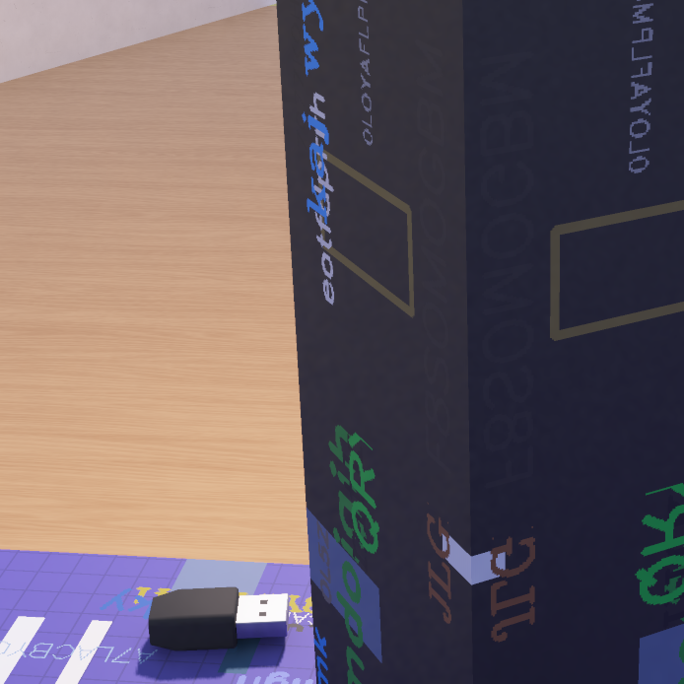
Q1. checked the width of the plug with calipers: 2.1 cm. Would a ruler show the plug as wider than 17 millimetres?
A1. Yes.

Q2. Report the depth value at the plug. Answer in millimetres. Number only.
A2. 546

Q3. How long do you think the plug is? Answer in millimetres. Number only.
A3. 45

